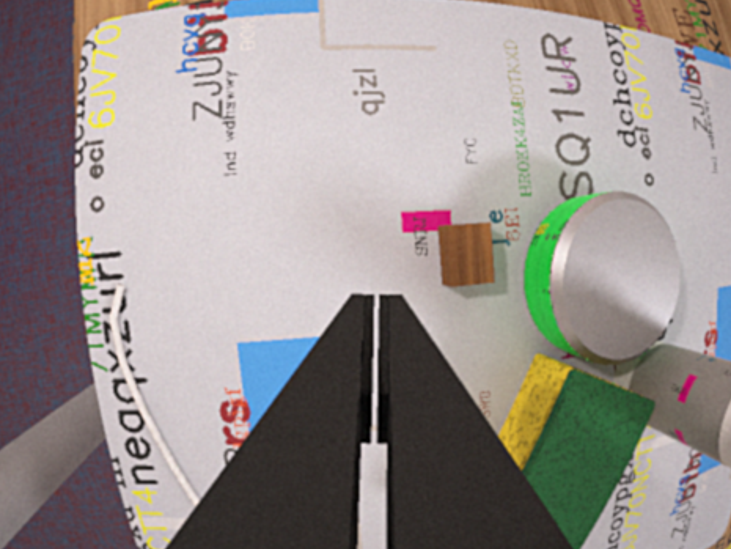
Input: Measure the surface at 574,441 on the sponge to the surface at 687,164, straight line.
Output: 18.8 cm
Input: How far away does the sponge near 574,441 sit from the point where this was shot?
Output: 18.9 cm
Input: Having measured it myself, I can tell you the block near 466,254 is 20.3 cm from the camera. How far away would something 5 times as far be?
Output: 101.5 cm
